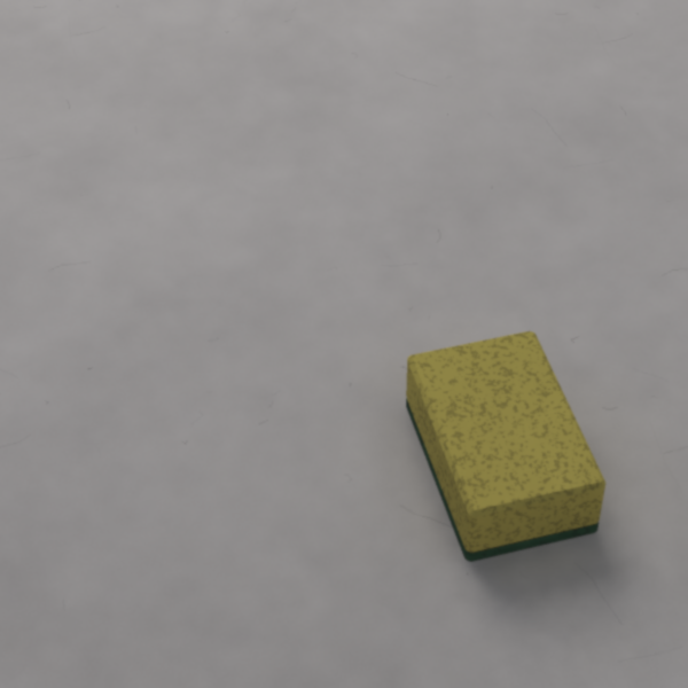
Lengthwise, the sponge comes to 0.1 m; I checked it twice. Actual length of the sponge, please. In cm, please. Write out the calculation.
Physical size ≈ 10.0 cm, as given
Answer: 10.0 cm
